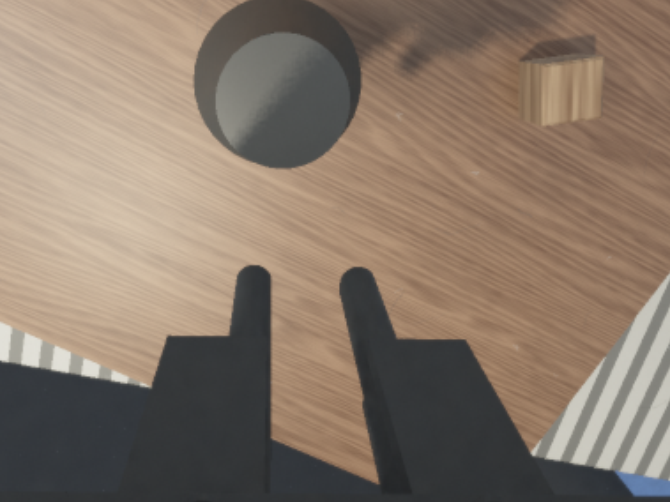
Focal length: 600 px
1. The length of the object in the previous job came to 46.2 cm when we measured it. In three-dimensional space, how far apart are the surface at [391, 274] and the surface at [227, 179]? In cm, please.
about 10 cm
